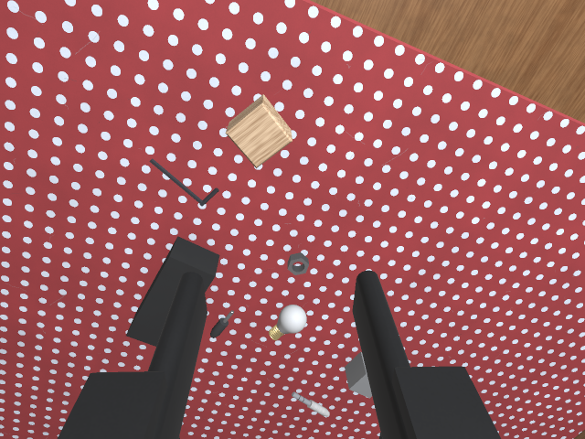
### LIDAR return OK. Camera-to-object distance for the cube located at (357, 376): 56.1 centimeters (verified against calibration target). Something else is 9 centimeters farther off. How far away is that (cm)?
65.1 centimeters.

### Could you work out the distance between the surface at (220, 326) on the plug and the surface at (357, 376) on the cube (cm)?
21.6 centimeters.

